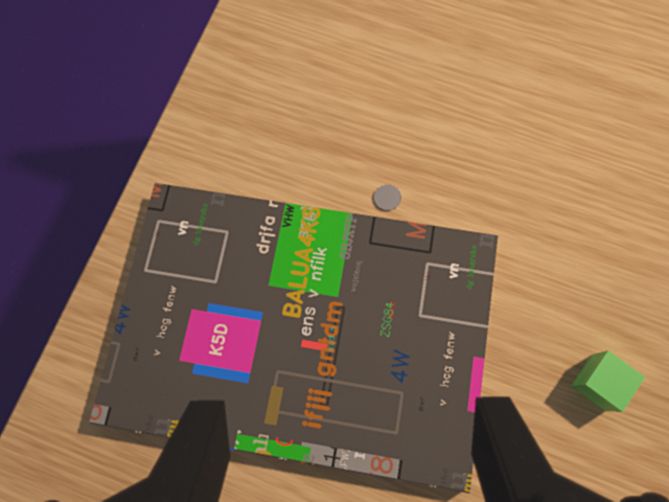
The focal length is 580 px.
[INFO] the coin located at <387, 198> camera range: 39 cm
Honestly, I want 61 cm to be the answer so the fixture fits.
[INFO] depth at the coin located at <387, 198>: 39 cm
